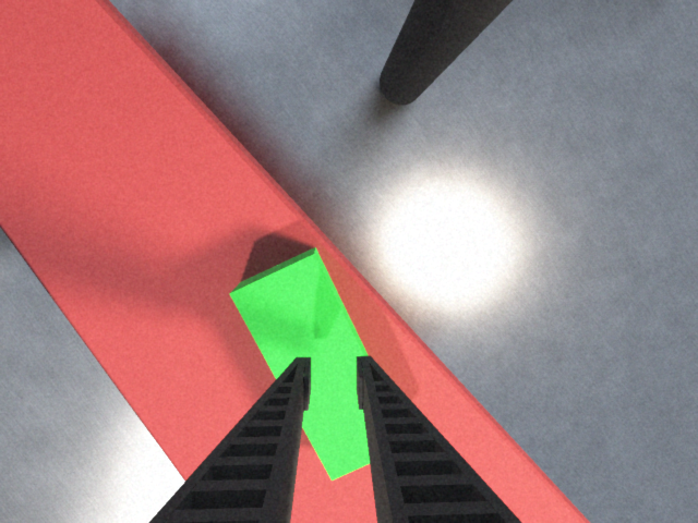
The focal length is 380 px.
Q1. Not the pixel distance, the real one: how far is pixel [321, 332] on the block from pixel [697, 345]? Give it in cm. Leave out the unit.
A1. 114.1

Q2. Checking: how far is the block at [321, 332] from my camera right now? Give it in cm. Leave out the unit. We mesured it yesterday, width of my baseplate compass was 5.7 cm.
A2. 15.8

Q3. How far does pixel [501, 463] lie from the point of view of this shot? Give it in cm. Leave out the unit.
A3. 19.7

